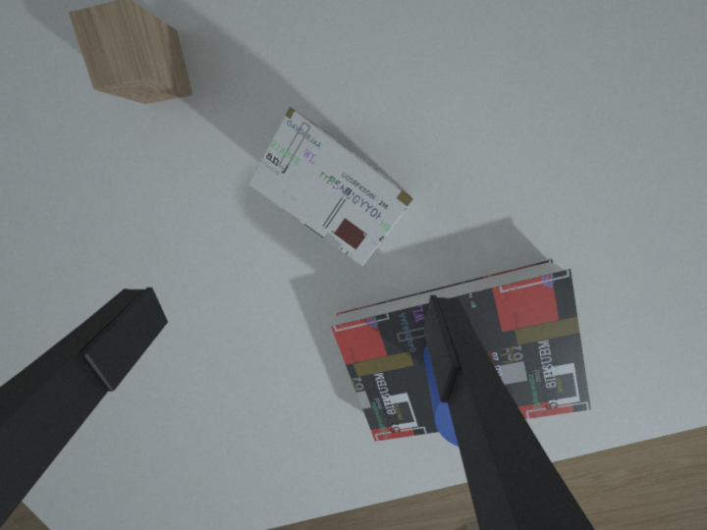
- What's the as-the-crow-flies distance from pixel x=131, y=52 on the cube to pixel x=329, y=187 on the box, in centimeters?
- about 16.6cm
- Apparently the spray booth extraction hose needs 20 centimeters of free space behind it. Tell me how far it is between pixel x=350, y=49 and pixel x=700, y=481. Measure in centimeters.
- about 228.7cm
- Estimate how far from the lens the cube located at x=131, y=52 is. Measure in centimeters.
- about 19.8cm
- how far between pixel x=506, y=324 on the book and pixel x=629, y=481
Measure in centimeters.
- about 193.9cm
